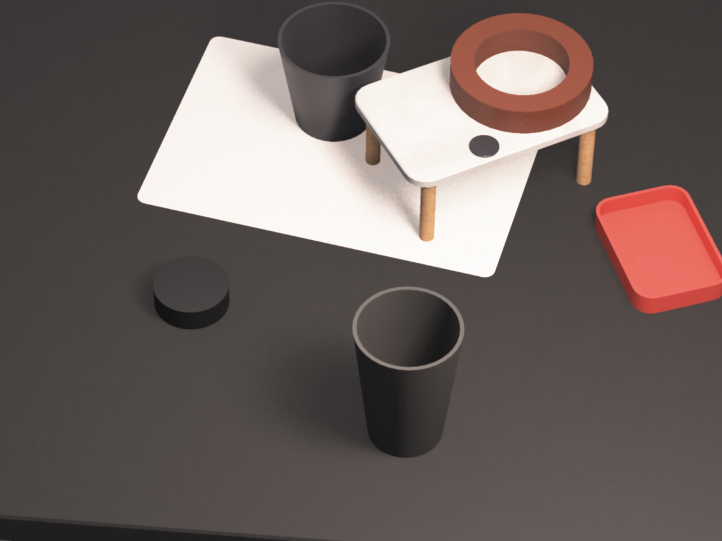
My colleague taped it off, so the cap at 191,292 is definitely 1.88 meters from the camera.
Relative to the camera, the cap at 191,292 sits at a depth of 1.88 meters.
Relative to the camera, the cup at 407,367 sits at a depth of 1.75 meters.
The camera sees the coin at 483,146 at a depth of 1.9 meters.
